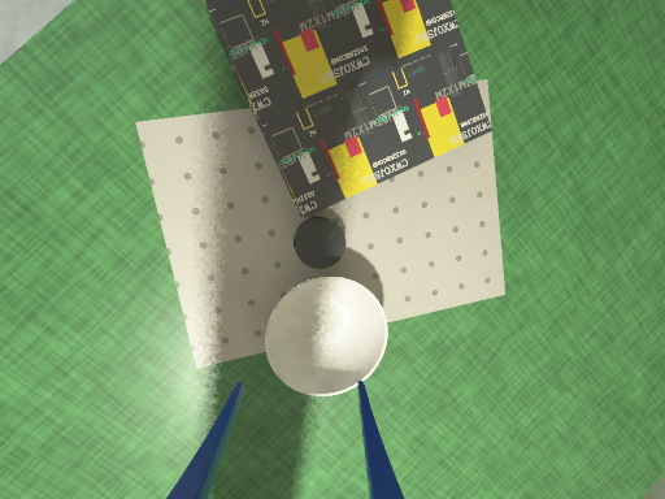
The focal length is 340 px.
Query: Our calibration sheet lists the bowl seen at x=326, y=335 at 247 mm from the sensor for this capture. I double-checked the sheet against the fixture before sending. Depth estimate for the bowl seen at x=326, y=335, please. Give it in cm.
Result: 24.7
